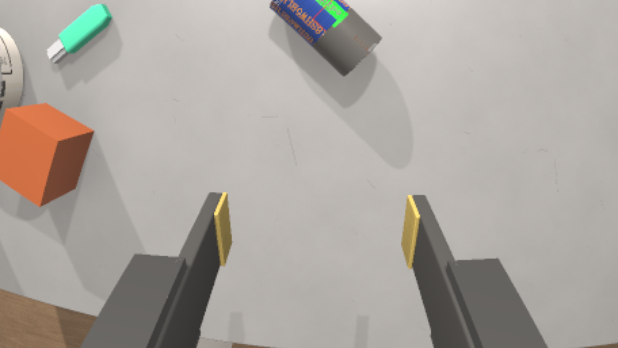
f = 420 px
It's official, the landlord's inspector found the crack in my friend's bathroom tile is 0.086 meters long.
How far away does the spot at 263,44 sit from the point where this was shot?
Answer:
0.255 meters
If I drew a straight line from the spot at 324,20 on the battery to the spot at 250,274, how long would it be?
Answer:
0.177 meters
